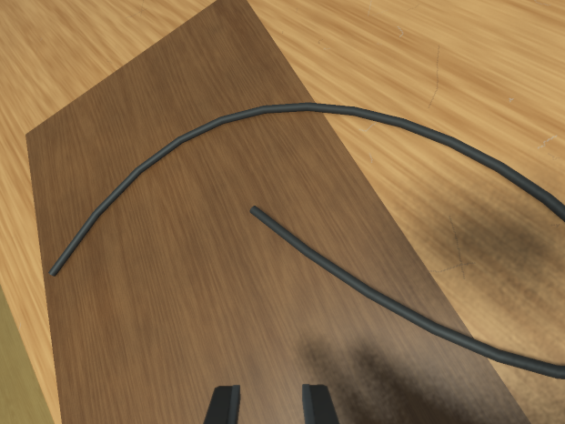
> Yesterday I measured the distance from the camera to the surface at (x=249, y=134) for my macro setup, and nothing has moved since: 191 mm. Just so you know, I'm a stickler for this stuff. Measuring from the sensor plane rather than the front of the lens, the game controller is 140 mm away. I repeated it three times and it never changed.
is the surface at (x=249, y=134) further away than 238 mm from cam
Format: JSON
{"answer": false}
